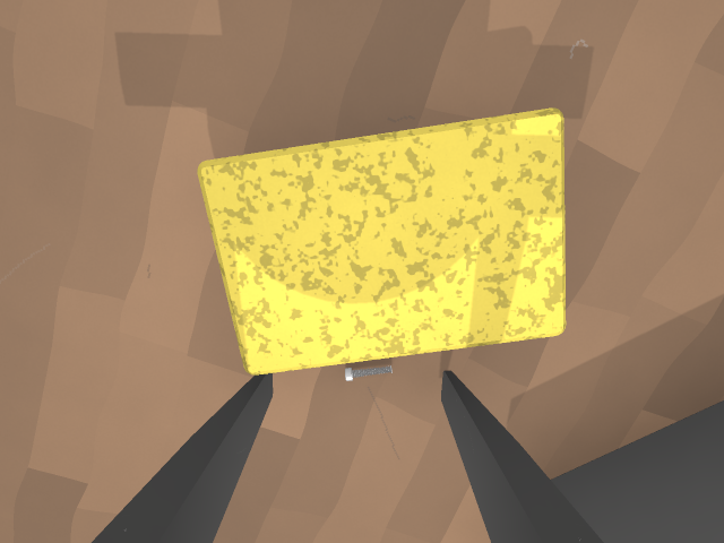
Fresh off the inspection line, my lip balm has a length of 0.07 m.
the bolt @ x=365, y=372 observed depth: 0.12 m.
